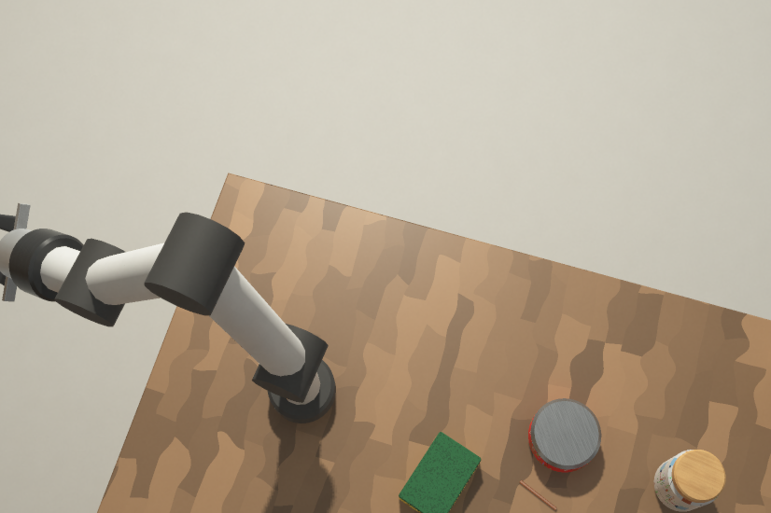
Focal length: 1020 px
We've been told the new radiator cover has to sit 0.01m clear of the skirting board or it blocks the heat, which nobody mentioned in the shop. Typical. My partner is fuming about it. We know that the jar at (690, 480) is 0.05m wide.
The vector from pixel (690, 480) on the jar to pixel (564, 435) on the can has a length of 0.13m.
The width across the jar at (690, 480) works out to 0.05m.
